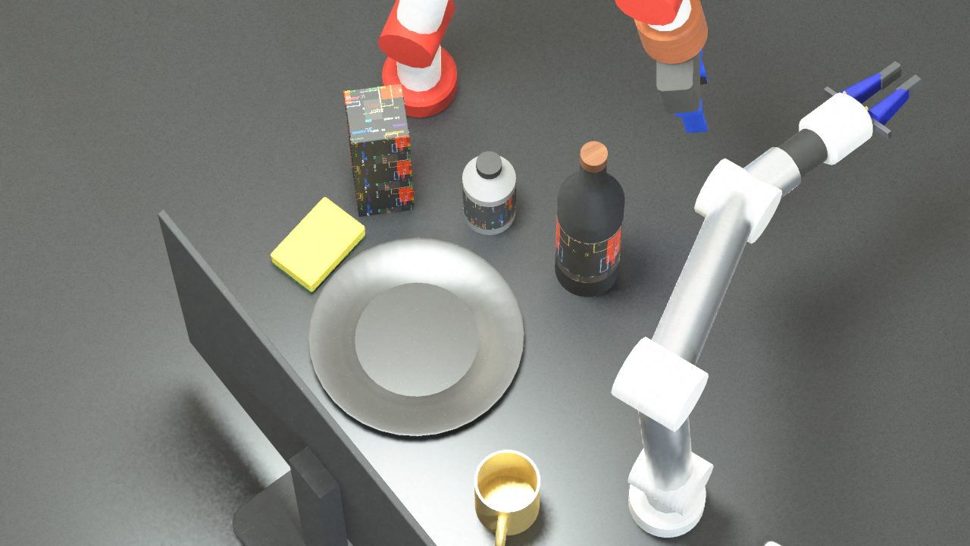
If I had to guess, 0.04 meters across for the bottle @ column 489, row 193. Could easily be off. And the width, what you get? 0.06 meters
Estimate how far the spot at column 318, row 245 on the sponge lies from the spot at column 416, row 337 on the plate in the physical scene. 0.16 meters
